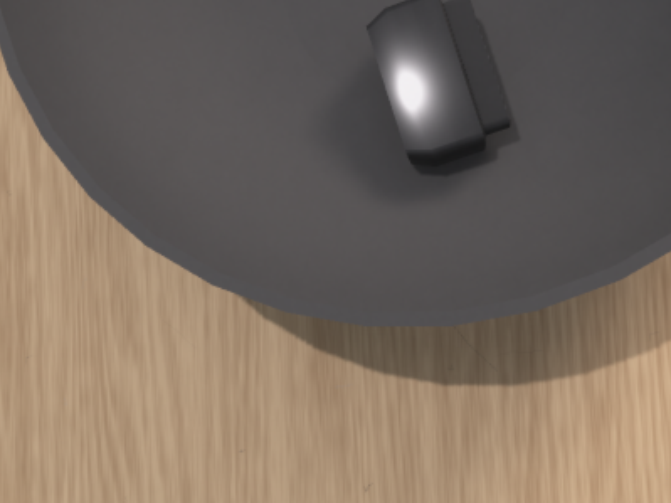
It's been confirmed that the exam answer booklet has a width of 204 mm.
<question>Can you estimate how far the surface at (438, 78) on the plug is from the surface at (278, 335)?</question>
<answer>I get 79 mm.</answer>
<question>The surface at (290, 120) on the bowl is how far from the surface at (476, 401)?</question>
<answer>~89 mm</answer>
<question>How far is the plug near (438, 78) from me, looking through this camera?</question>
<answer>Maybe 182 mm.</answer>
